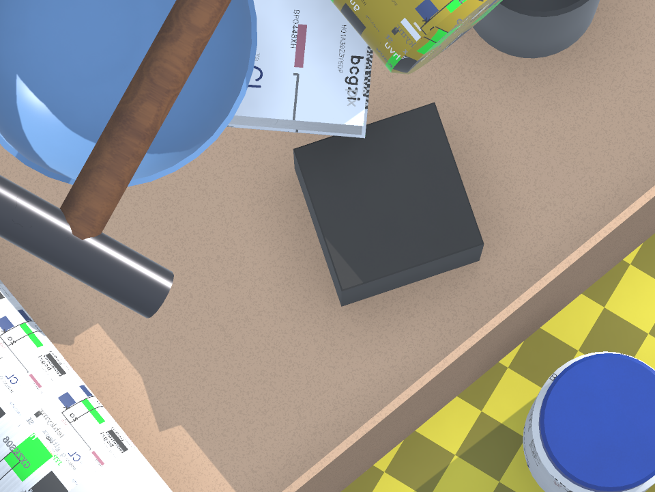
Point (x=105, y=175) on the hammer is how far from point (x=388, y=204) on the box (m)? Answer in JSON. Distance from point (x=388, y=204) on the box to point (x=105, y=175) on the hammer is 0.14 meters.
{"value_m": 0.14}

